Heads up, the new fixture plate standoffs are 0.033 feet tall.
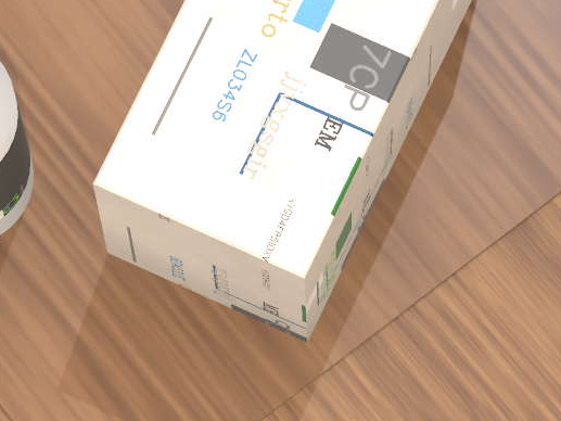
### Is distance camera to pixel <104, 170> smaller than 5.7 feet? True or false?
True

